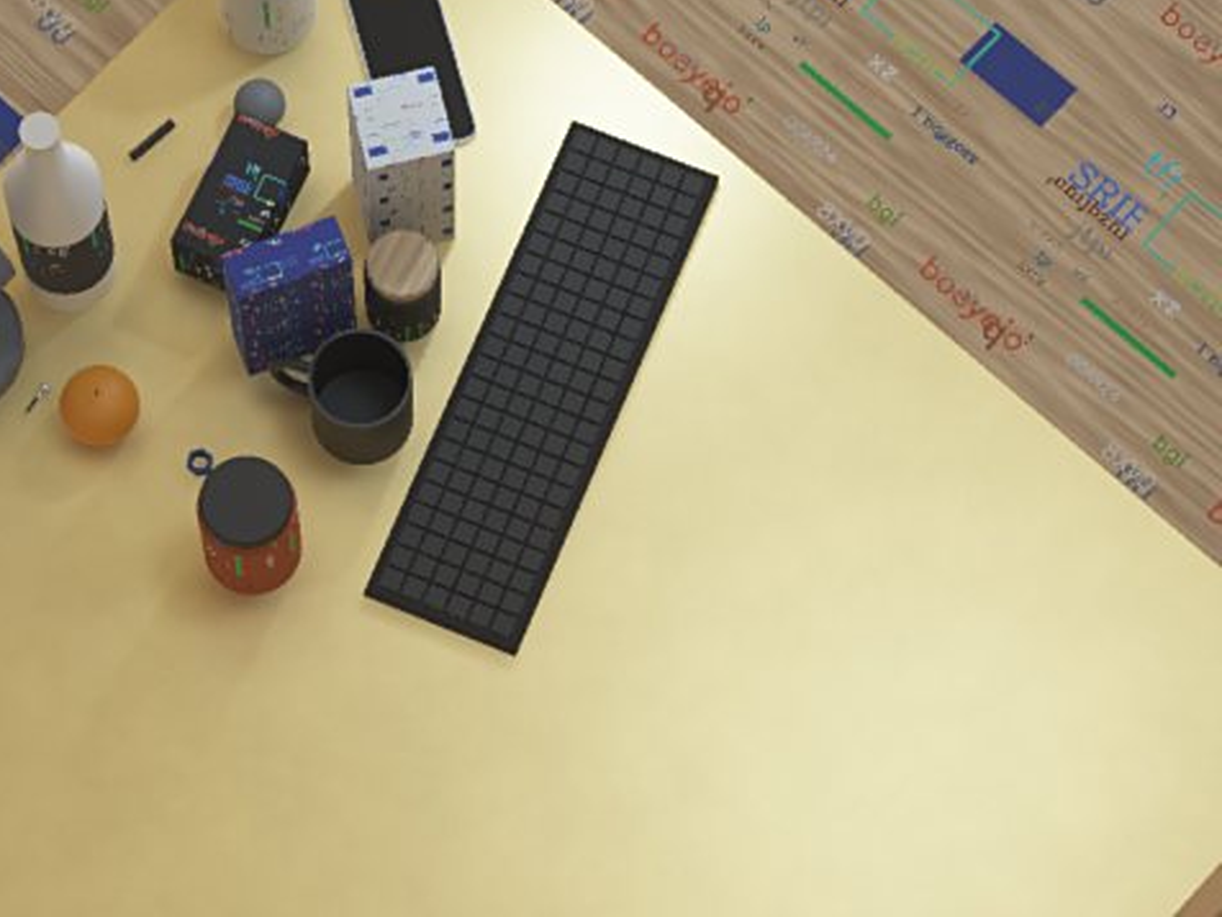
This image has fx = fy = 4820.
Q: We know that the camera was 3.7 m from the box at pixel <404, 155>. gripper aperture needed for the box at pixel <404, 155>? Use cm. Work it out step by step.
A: Distance from the camera ≈ 370.0 cm (from the question)
Endpoints: (354, 162), (453, 153)
Apparent size = sqrt((453 - 354)^2 + (162 - 153)^2) = 99 px
True size = distance from the camera * apparent size / focal length = 370.0 * 99 / 4820 = 7.6 cm
